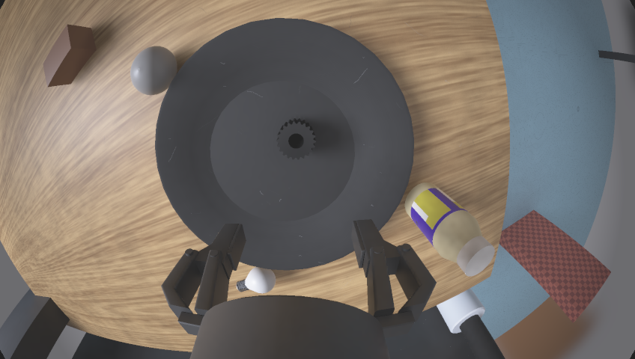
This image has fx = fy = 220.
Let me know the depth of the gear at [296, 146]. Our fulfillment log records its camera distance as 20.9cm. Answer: 20.9cm.
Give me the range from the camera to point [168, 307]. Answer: Around 32.7cm.
